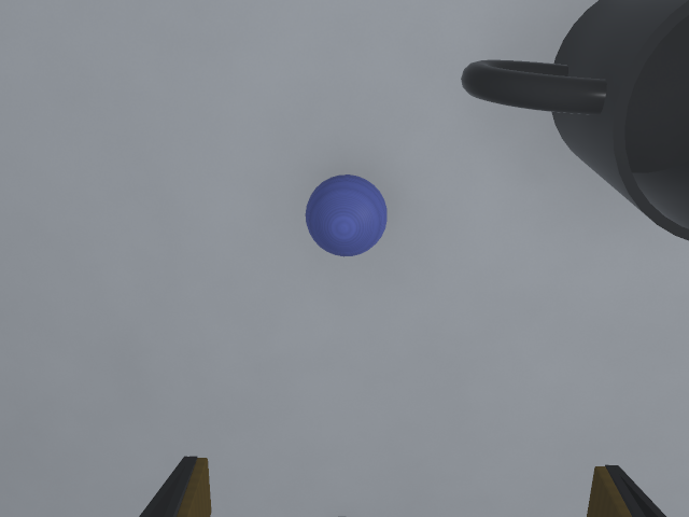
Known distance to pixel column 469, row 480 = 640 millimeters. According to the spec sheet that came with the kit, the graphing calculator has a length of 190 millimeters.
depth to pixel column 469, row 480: 640 millimeters
